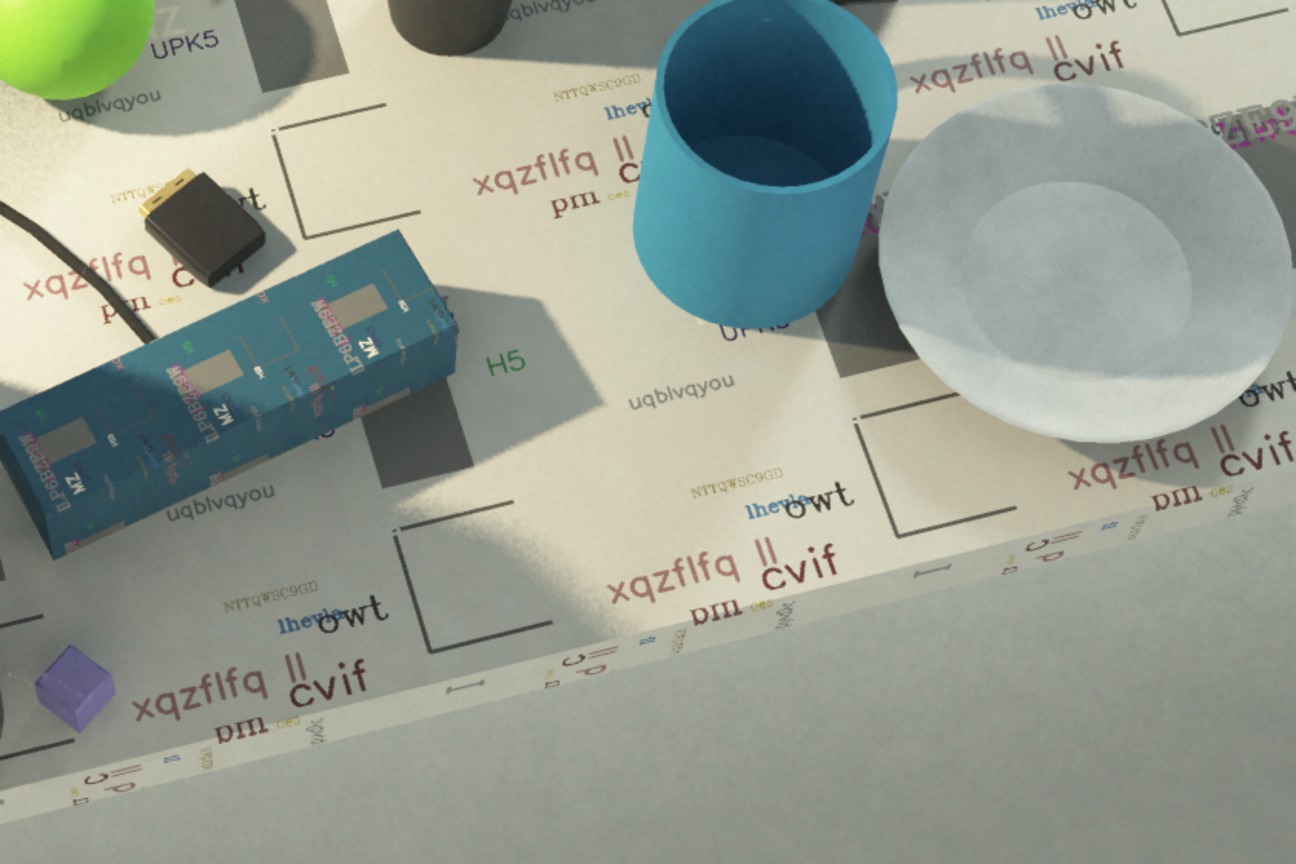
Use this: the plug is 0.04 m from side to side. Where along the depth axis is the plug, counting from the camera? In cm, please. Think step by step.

Real span ≈ 4.0 cm (your figure)
Edges: (164, 188), (239, 263)
Span in the image = √((239 - 164)² + (263 - 188)²) = 106 px
Focal length ≈ 3270 px
Depth = focal length × real span / span in the image = 3270 × 4.0 / 106 = 123.4 cm
